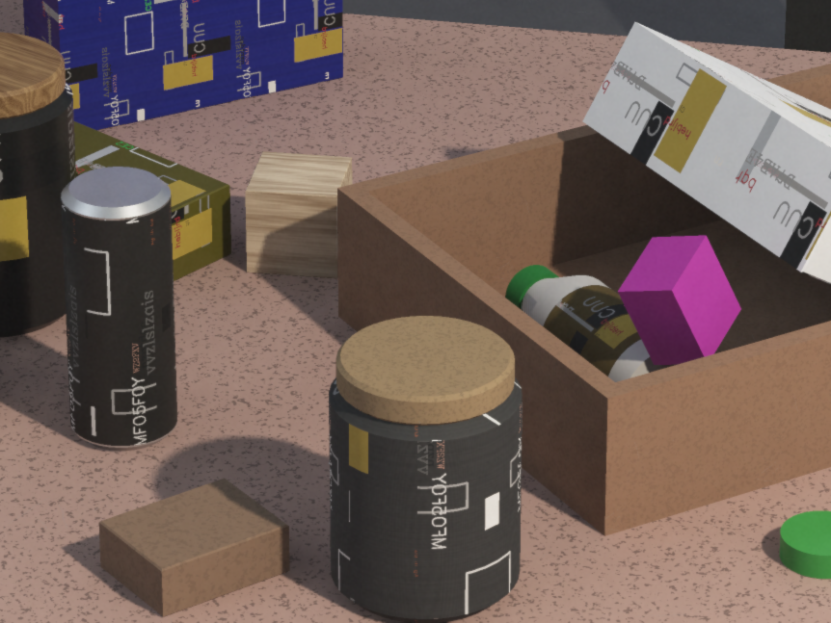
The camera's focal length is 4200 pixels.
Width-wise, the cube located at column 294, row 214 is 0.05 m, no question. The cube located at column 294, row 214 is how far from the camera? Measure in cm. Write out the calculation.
Actual span = 5.0 cm (from the question)
Opposite edges: (245, 211), (337, 217)
Span in the image = sqrt((337 - 245)^2 + (217 - 211)^2) = 92 px
Distance from the camera = focal length * actual span / span in the image = 4200 * 5.0 / 92 = 228.3 cm
